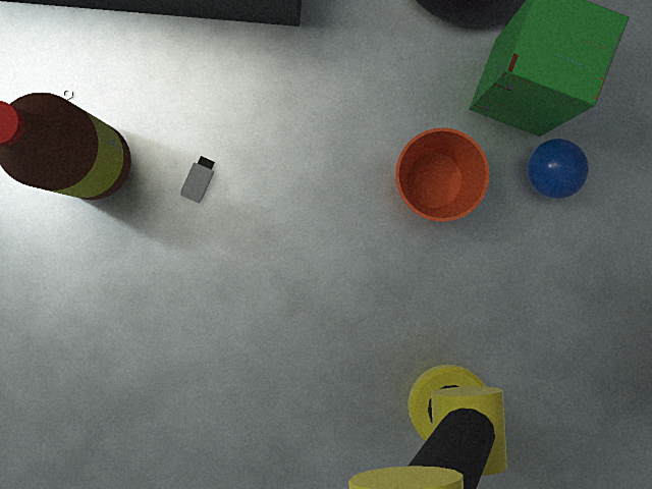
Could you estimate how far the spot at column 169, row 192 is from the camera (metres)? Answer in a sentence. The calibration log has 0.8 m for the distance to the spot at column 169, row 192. Seen from the camera, the spot at column 169, row 192 lies at a depth of 0.8 m.
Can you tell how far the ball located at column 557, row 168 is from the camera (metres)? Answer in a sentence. The distance between the lens and the ball located at column 557, row 168 is 0.76 m.
